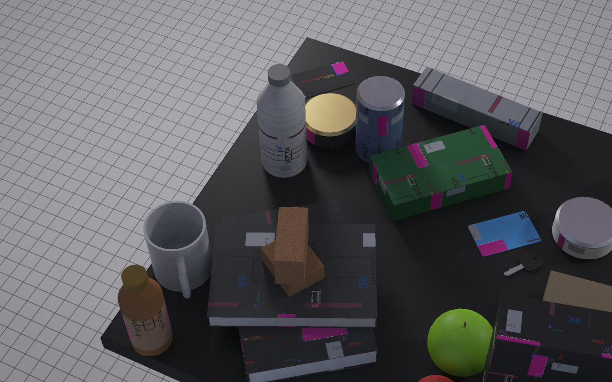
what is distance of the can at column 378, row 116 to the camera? Estimated at 138 centimetres.
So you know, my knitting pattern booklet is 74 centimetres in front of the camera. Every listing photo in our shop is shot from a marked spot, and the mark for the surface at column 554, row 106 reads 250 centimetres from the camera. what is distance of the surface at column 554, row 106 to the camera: You said it's 250 centimetres.
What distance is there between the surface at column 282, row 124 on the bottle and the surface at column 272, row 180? I get 11 centimetres.
